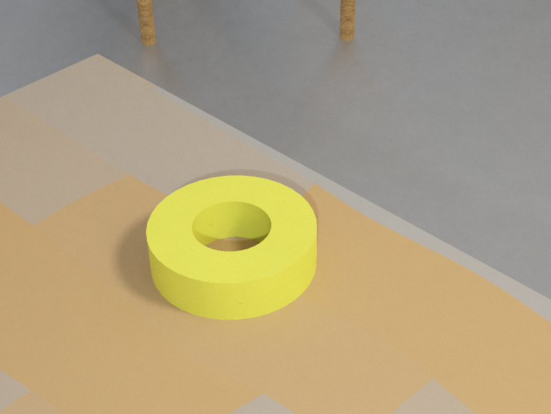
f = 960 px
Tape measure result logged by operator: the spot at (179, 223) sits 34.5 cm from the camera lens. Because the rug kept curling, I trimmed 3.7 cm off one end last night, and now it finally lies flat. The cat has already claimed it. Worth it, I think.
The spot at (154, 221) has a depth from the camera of 34.6 cm.
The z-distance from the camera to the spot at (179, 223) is 34.5 cm.
